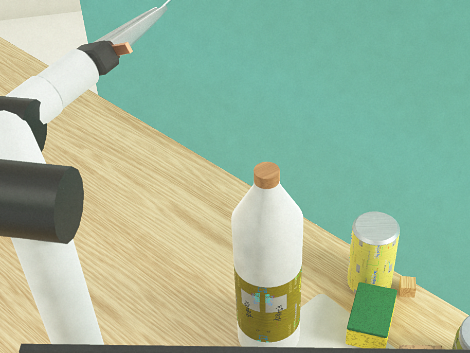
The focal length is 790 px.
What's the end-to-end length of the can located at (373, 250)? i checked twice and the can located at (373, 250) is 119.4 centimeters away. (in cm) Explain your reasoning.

Depth ≈ 119.4 cm (given)
Edge pixels: (370, 283), (377, 212)
Span in pixels = sqrt((377 - 370)^2 + (283 - 212)^2) = 71 px
Physical span = depth * span in pixels / focal length = 119.4 * 71 / 790 = 10.7 cm
